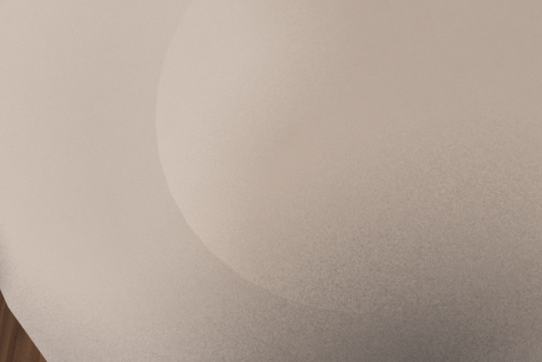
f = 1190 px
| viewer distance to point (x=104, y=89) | 33 cm. |
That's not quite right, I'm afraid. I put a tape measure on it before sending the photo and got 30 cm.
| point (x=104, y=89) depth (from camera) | 30 cm. |
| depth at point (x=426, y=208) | 27 cm. |
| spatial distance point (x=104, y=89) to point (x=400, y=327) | 10 cm. |
